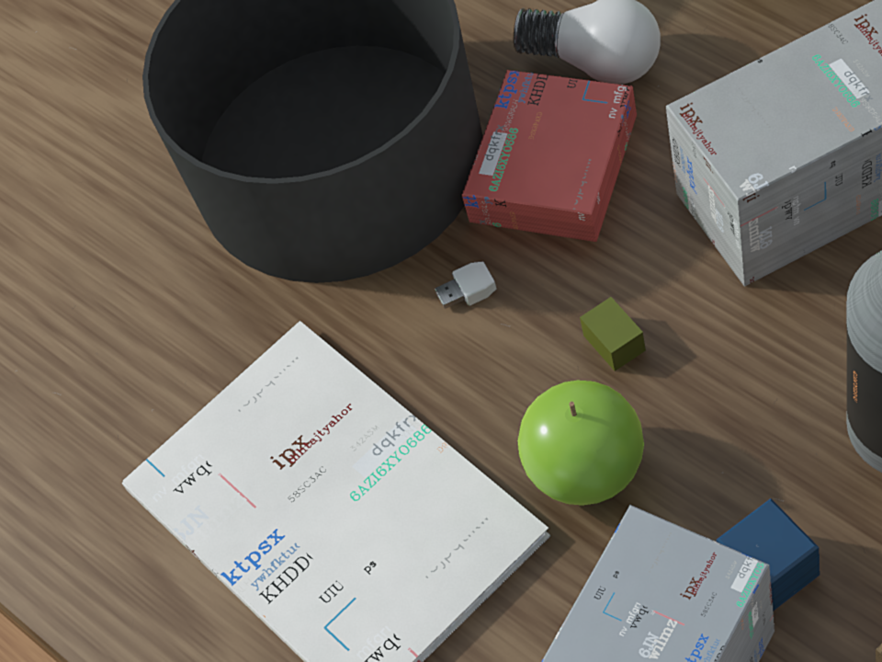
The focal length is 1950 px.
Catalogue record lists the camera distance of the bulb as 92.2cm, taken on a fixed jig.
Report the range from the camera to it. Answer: 92.2cm
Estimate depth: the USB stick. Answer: 89.5cm
